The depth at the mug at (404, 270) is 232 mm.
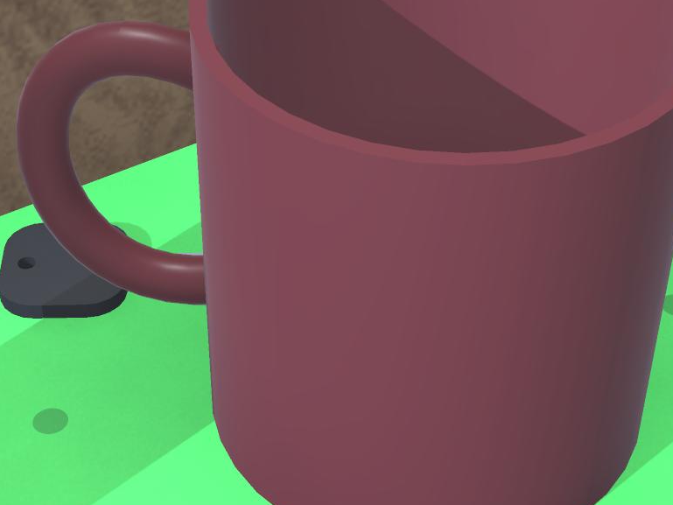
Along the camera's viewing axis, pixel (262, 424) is 271 mm out.
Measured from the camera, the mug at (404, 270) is 232 mm away.
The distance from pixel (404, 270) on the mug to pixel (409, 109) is 83 mm.
